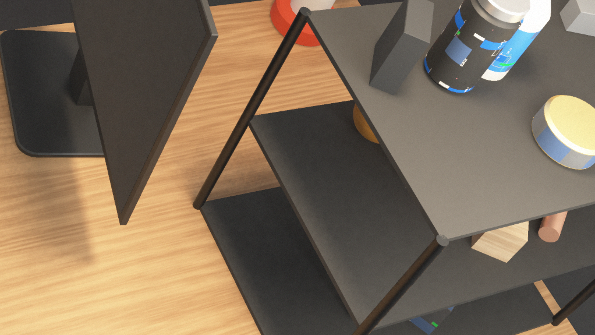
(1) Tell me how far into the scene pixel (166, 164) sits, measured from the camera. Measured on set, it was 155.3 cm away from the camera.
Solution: 155.3 cm
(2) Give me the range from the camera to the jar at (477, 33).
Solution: 119.6 cm
